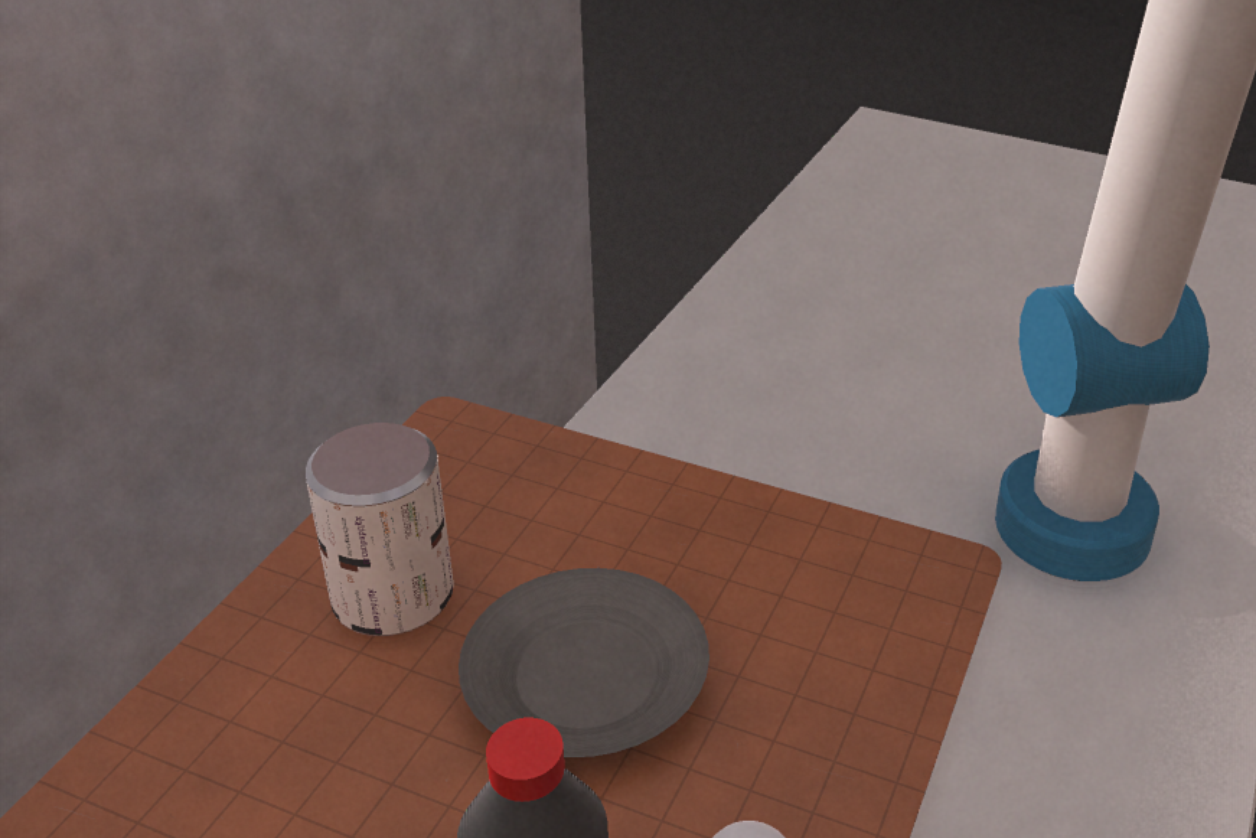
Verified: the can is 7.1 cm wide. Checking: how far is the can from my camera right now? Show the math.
Actual size ≈ 7.1 cm (from the question)
Edges: (319, 539), (444, 518)
Size in pixels = sqrt((444 - 319)^2 + (539 - 518)^2) = 127 px
Focal length ≈ 1340 px
Depth = focal length * actual size / size in pixels = 1340 * 7.1 / 127 = 74.9 cm
